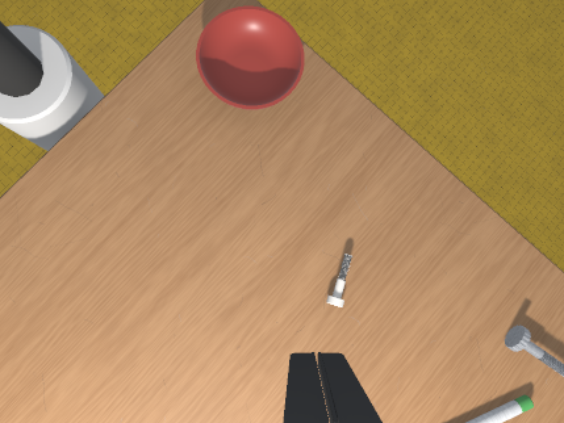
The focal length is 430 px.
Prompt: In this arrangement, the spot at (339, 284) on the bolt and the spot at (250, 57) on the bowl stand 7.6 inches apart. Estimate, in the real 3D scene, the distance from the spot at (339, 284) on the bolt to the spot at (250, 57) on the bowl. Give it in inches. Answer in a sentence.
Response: The answer is 7.6 inches.

